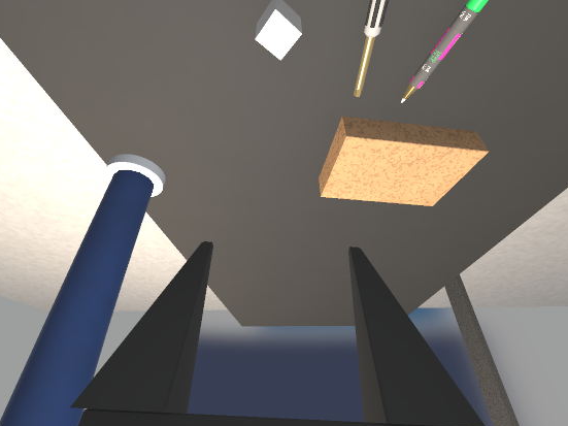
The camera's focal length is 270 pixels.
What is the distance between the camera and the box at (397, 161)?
37.8 centimetres.
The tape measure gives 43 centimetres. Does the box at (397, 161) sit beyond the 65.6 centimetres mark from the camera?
No.
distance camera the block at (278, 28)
27.5 centimetres.
